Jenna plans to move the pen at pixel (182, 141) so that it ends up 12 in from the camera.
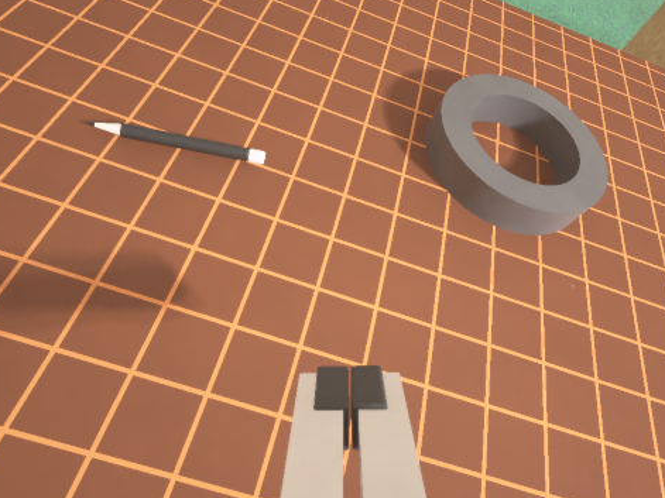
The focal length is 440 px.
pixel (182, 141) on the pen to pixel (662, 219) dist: 12.6 in
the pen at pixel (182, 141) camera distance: 9 in
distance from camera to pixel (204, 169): 9.1 in
